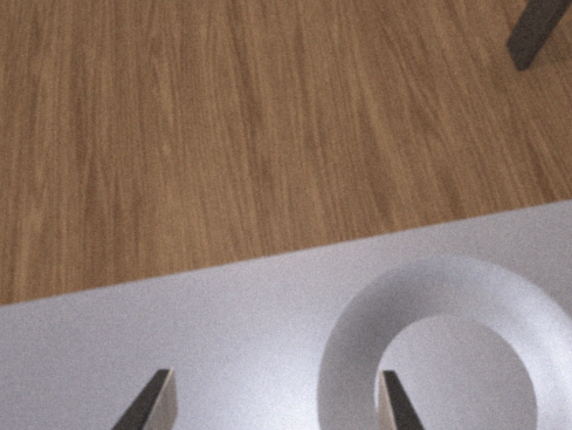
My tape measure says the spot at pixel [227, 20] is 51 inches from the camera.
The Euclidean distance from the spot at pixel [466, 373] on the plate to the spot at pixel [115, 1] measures 56 inches.
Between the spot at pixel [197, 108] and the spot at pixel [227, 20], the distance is 12 inches.
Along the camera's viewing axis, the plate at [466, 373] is 12 inches out.
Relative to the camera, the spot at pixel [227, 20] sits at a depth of 51 inches.
